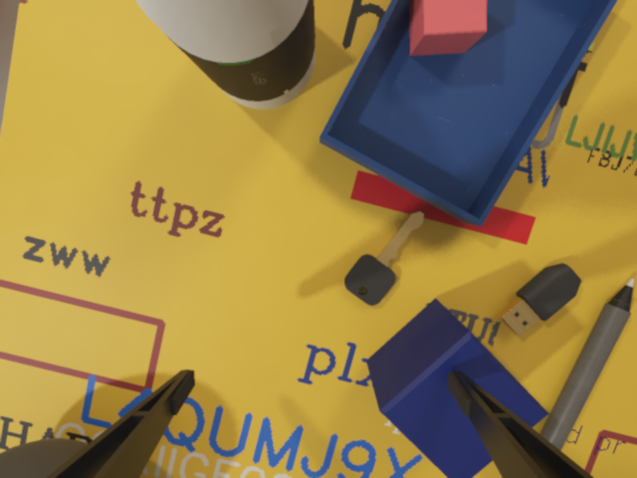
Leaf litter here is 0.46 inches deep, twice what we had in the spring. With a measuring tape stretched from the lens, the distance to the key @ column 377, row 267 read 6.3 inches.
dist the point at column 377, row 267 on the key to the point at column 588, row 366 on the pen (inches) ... 3.9
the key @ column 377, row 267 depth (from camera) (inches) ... 6.3
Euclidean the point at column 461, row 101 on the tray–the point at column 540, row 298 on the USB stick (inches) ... 3.4
